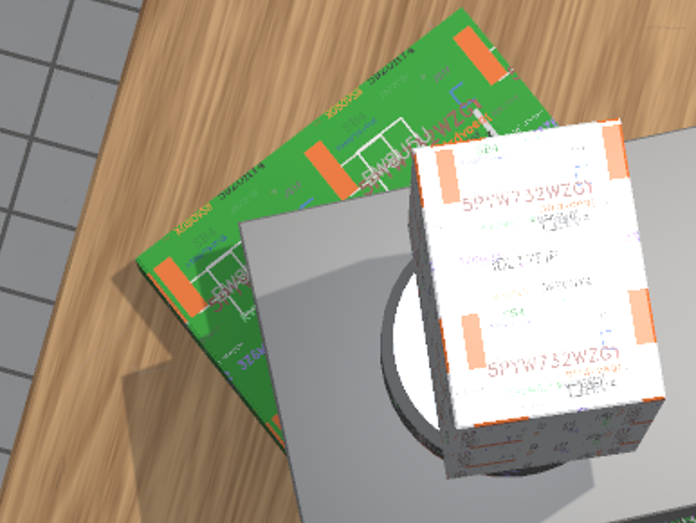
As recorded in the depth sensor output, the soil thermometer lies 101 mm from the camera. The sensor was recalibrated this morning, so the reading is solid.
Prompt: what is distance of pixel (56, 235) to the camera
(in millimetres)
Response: The range from the camera to pixel (56, 235) is 2163 mm.

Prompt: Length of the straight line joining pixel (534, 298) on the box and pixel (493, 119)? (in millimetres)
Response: Between pixel (534, 298) on the box and pixel (493, 119), the distance is 228 mm.

